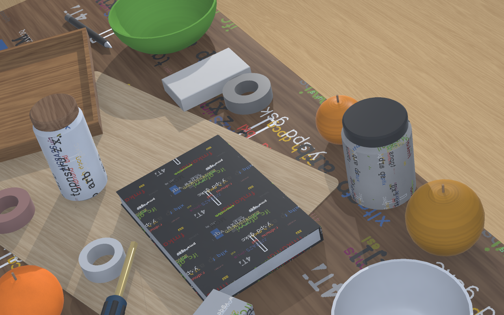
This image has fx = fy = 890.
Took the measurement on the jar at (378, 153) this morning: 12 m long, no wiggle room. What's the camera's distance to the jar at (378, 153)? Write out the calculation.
12 m can't be right, so I'll go by the picture.
Actual size ≈ 12.3 cm
Endpoints: (373, 97), (384, 209)
Size in pixels = √((384 - 373)² + (209 - 97)²) = 113 px
Depth = focal length × actual size / size in pixels = 890 × 12.3 / 113 = 96.9 cm
